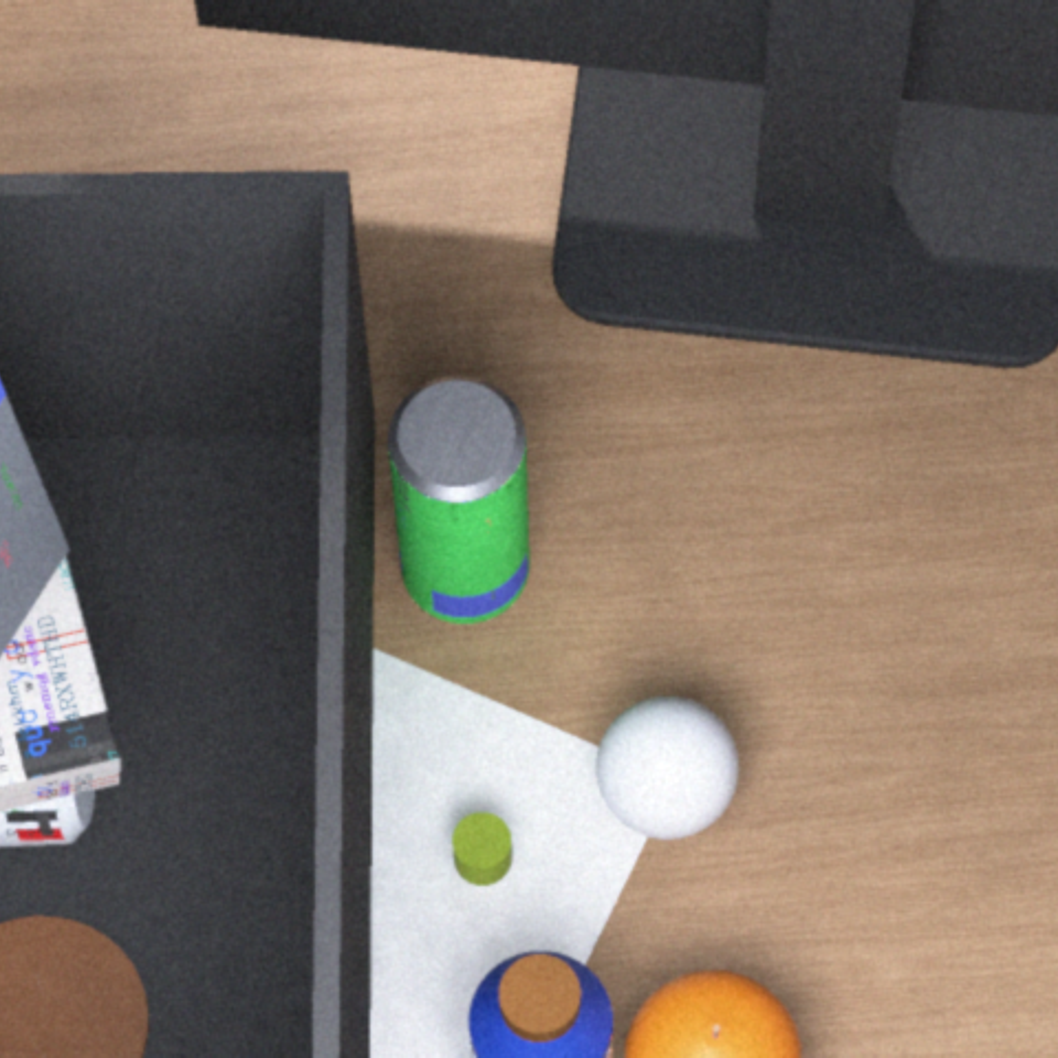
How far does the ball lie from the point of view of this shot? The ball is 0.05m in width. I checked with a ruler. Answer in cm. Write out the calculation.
Physical size = 5.0 cm, as given
Endpoints: (598, 768), (737, 768)
Size in pixels = 737 - 598 = 139 px
Focal length ~ 4170 px
Distance = focal length * physical size / size in pixels = 4170 * 5.0 / 139 = 150.0 cm
